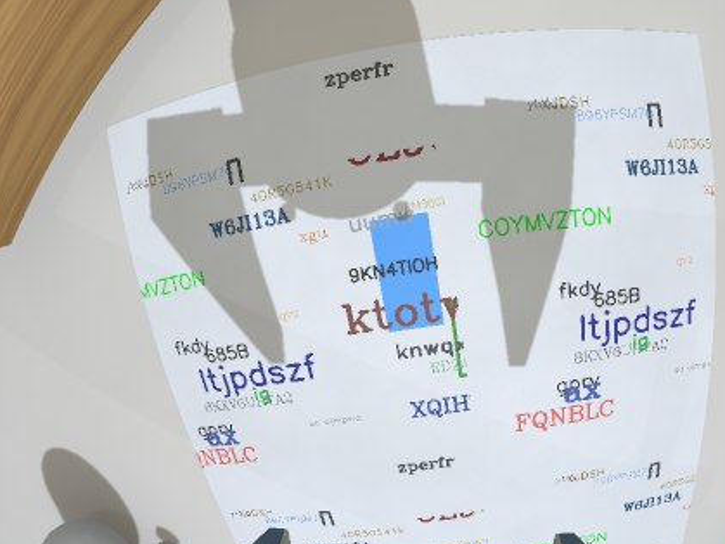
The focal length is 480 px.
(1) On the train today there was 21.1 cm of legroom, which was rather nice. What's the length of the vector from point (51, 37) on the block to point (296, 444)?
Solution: Roughly 16.7 cm.
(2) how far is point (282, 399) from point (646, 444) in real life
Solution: 14.3 cm
